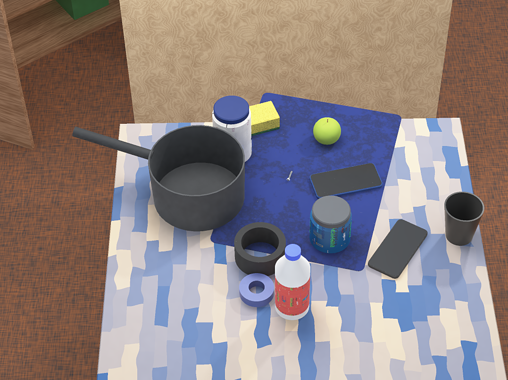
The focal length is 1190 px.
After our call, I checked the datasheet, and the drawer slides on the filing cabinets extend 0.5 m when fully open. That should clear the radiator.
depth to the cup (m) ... 2.5
